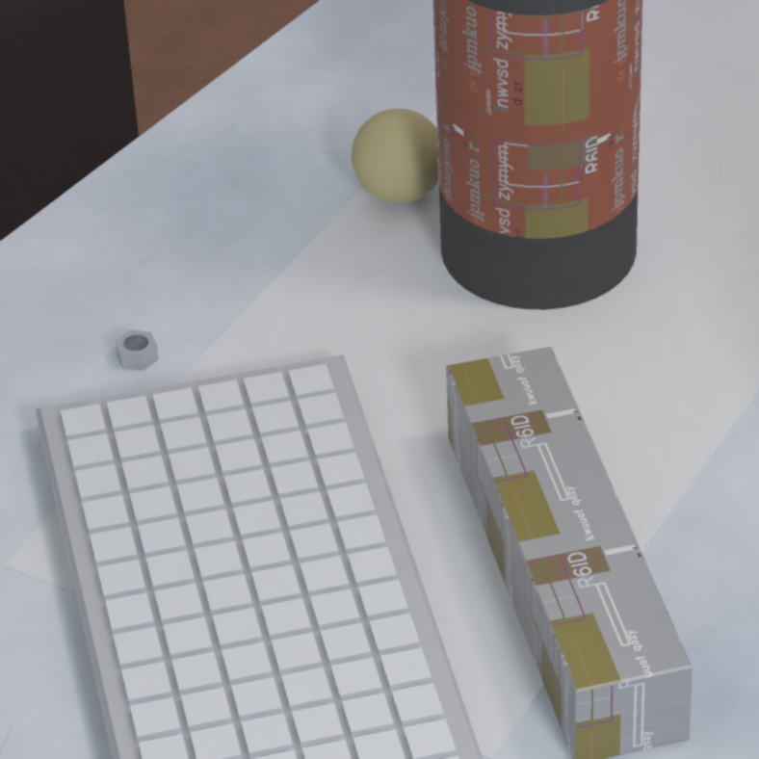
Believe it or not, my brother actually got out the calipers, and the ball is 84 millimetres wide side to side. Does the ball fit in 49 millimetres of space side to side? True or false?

False.

